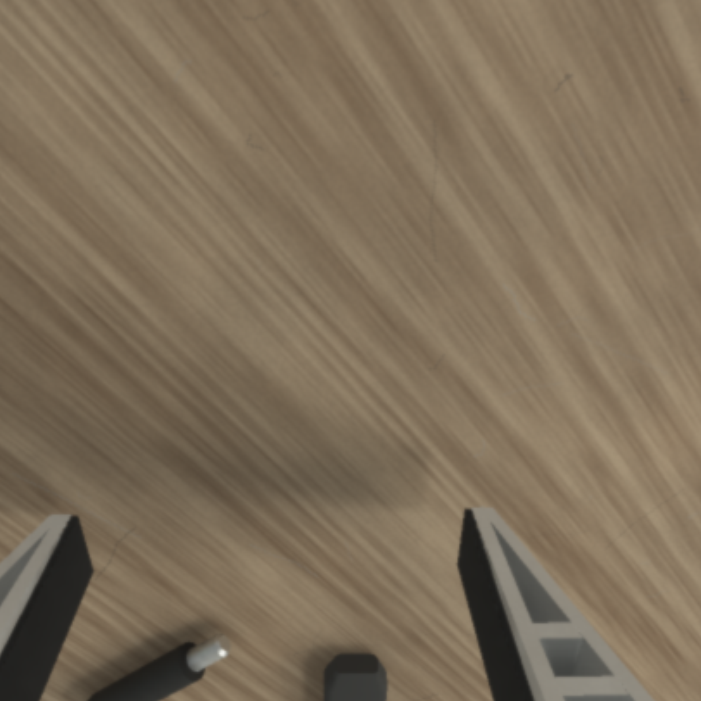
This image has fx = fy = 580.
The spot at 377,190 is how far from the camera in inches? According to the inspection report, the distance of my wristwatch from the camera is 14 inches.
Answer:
3.8 inches, roughly.
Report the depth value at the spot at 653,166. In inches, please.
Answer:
3.8 inches, roughly.
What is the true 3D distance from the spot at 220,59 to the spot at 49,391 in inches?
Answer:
Roughly 2.7 inches in a straight line.
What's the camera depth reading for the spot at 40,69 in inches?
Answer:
Around 3.4 inches.
